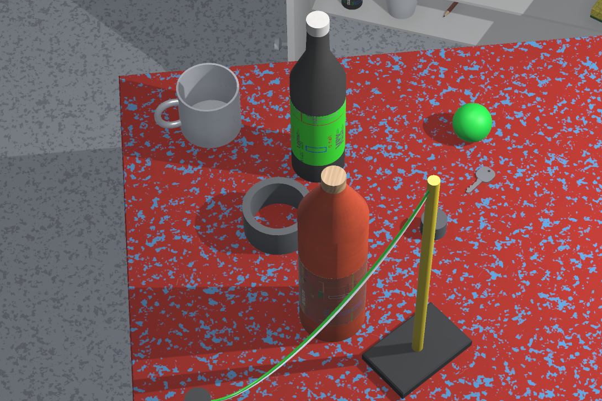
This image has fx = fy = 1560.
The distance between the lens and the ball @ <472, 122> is 2.21 m.
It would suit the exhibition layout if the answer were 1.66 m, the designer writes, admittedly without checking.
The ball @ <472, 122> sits 2.21 m from the camera.
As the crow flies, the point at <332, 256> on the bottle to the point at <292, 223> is 0.29 m.
